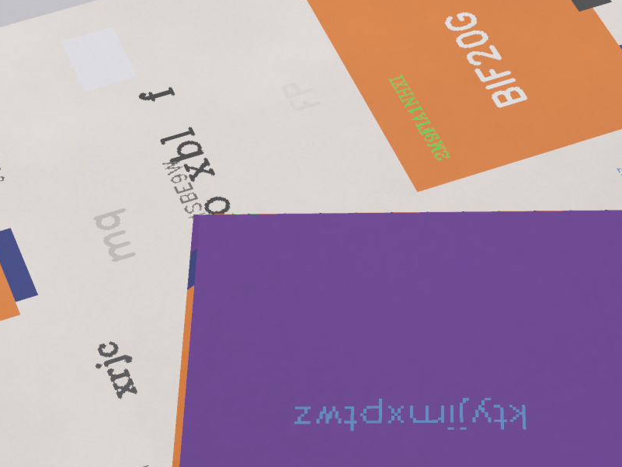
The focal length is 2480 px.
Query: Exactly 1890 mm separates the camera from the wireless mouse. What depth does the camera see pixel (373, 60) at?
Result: 540 mm
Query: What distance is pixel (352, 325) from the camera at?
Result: 245 mm
